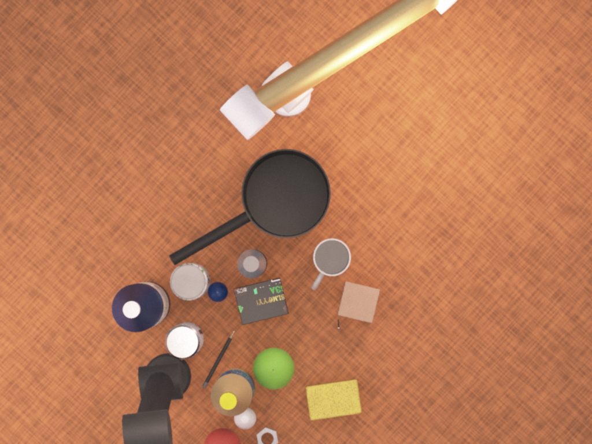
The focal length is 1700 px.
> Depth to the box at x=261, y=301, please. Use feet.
10.9 ft.
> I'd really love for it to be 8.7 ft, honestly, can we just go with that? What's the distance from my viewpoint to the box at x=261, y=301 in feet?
10.9 ft.
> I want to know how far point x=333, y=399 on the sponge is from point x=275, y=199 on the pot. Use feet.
1.3 ft.
